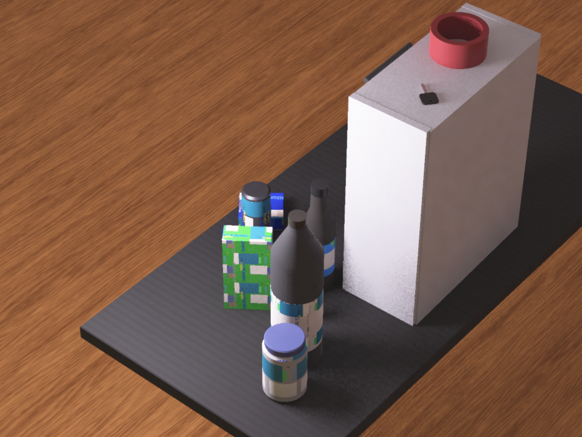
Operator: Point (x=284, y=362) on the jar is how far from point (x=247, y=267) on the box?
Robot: around 0.23 m
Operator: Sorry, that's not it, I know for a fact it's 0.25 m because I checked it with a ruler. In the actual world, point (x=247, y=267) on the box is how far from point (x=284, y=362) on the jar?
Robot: 0.25 m
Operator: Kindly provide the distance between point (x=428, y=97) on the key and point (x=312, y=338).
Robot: around 0.48 m
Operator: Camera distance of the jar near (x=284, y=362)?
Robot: around 2.92 m
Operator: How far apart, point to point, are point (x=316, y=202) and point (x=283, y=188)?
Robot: around 0.37 m
